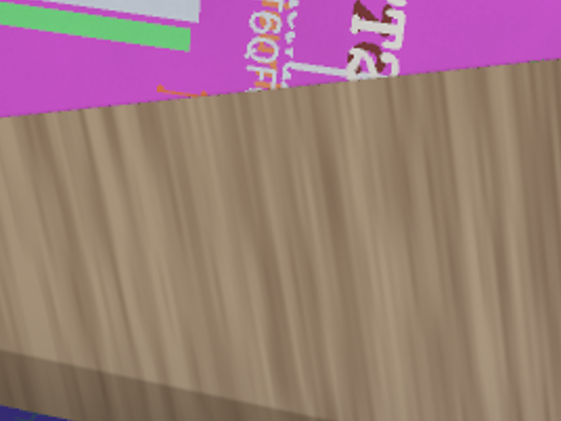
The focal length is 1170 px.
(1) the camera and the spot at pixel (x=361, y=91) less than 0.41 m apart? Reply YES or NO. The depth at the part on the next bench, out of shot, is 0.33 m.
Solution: YES
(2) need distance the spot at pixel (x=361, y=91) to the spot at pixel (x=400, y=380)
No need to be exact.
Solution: 0.07 m
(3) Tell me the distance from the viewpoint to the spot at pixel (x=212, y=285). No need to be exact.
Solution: 0.28 m
